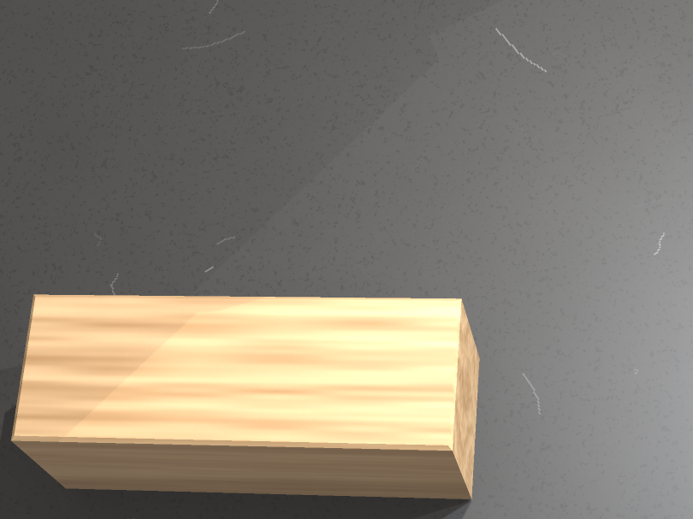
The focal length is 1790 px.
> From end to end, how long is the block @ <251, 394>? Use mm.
164
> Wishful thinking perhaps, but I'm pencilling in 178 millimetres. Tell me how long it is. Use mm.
164
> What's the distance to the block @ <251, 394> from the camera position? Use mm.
615
